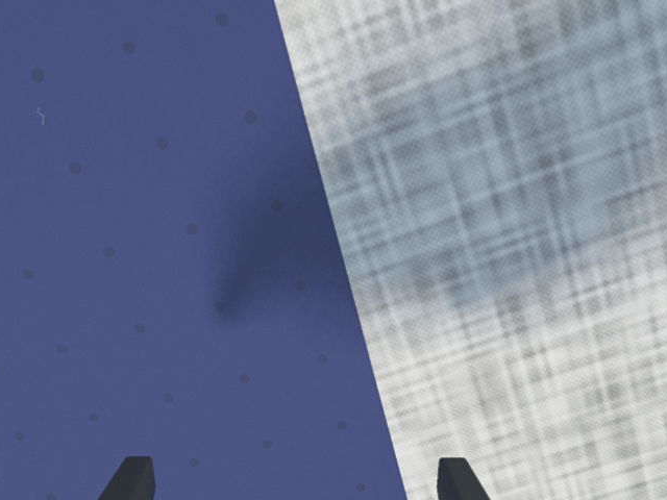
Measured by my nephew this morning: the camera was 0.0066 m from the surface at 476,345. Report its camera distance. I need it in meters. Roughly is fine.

0.0066 m can't be right. It looks like about 0.18 m.

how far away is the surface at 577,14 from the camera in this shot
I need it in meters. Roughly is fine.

0.15 m

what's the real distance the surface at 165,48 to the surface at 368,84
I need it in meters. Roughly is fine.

0.06 m

